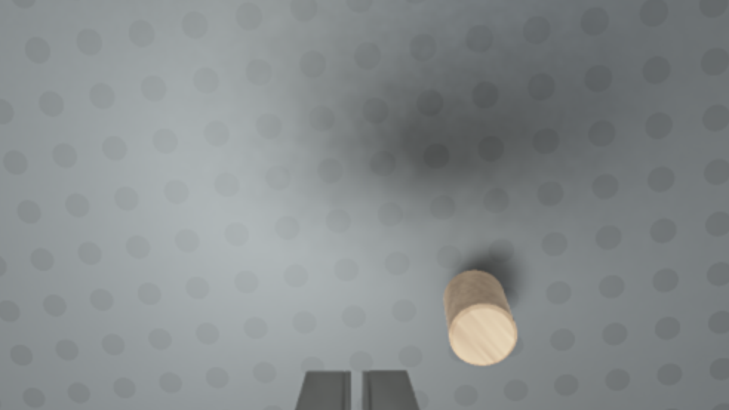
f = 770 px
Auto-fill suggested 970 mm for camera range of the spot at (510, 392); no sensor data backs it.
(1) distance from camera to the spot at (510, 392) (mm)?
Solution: ~292 mm
